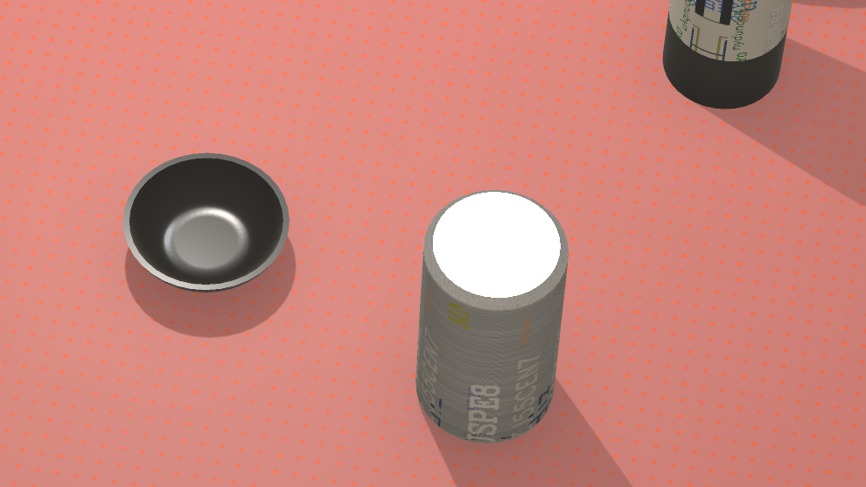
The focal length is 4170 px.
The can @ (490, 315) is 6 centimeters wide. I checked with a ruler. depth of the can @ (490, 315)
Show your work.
True size = 6.0 cm (given)
Endpoints: (420, 311), (560, 322)
Size in pixels = sqrt((560 - 420)^2 + (322 - 311)^2) = 140 px
Distance from the camera = focal length * true size / size in pixels = 4170 * 6.0 / 140 = 178.7 cm
